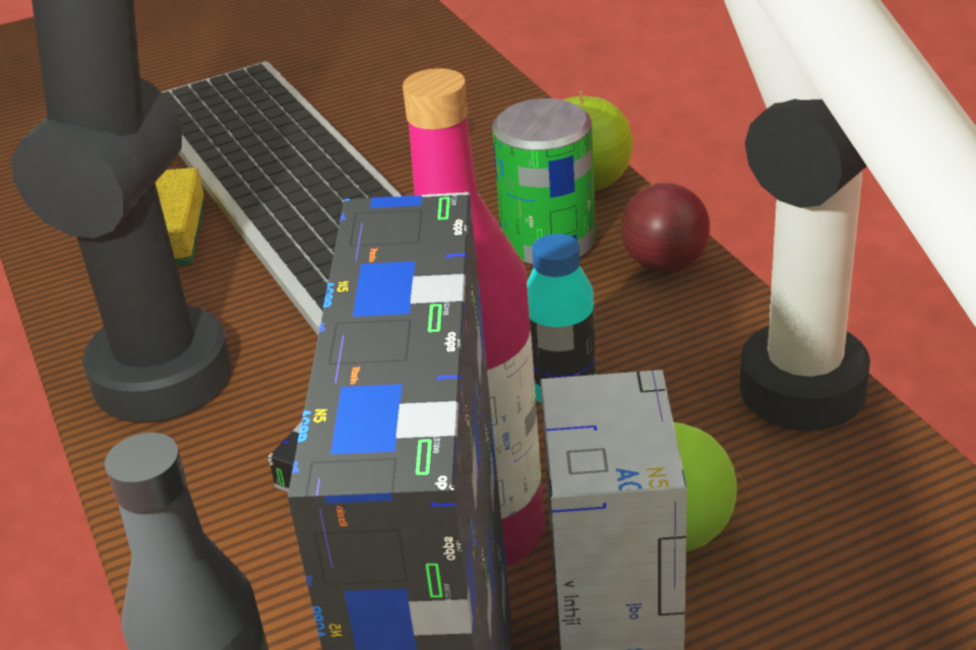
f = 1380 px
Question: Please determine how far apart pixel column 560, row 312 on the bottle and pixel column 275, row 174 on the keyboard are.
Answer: 15.5 inches.

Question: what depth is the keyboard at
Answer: 46.2 inches.

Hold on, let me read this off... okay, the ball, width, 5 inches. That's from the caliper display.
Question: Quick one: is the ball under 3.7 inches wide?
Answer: Nope.

